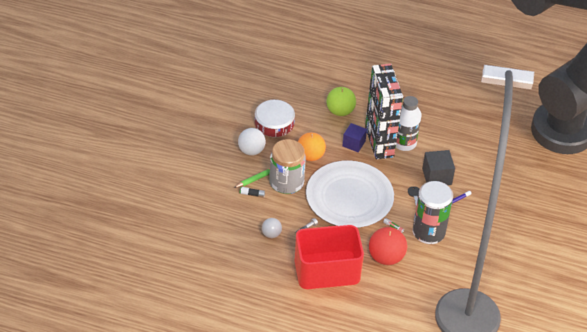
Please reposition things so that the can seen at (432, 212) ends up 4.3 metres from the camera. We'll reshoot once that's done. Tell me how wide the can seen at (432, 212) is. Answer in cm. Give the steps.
Distance ≈ 246.7 cm
Edges: (416, 209), (448, 215)
Size in the image = √((448 − 416)² + (215 − 209)²) = 33 px
Focal length ≈ 1280 px
True size = distance × size in the image / focal length = 246.7 × 33 / 1280 = 6.4 cm
